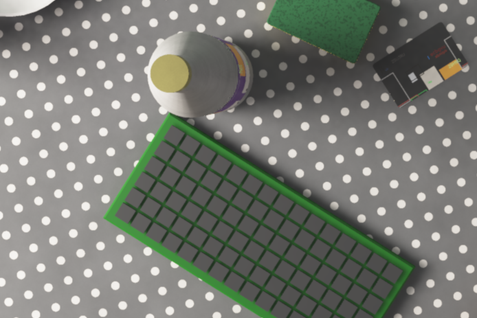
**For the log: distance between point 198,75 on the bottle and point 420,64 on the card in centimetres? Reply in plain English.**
It comes to 31.5 cm.

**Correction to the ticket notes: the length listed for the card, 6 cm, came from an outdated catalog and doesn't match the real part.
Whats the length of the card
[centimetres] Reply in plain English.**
8.4 cm end to end.

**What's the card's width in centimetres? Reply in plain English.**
5.3 cm wide.

